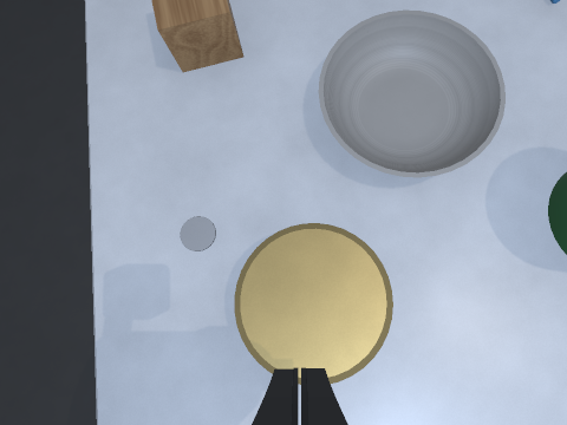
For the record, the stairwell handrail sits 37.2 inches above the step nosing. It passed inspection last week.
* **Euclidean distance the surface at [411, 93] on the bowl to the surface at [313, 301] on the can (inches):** 6.1
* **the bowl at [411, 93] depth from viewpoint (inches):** 10.4
